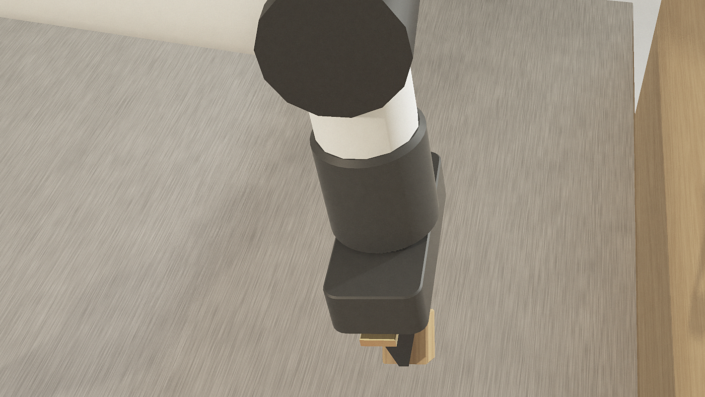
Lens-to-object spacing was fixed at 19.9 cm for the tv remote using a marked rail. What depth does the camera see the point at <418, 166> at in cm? 50.2 cm
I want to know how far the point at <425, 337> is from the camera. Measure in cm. 59.7 cm
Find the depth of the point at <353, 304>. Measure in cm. 51.2 cm
